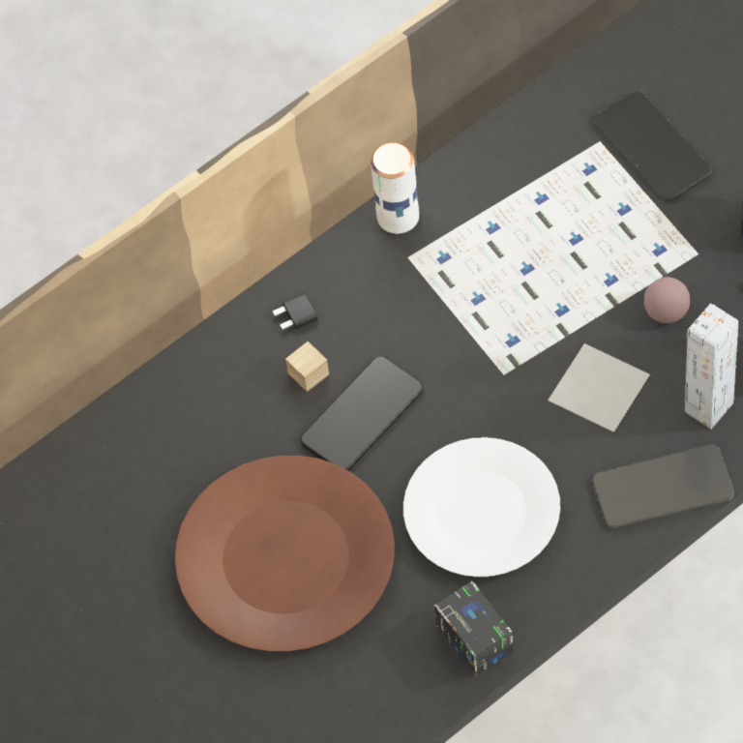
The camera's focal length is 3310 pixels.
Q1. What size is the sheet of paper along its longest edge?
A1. 0.29 metres or so.

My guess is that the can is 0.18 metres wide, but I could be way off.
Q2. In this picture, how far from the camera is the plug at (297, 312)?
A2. Approximately 4.1 metres.

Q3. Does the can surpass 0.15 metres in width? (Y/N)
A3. N

